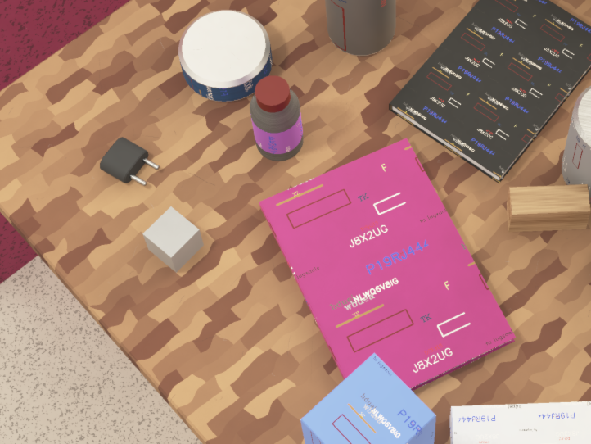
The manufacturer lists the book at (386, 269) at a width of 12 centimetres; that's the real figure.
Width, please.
The stated value is 12 centimetres.
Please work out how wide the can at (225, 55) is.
7 centimetres
